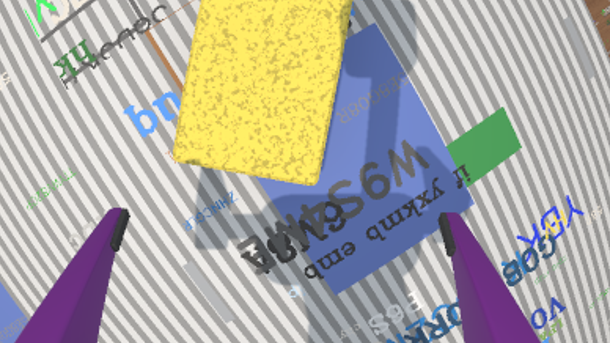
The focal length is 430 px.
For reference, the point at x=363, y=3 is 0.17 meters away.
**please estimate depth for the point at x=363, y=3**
0.17 meters.

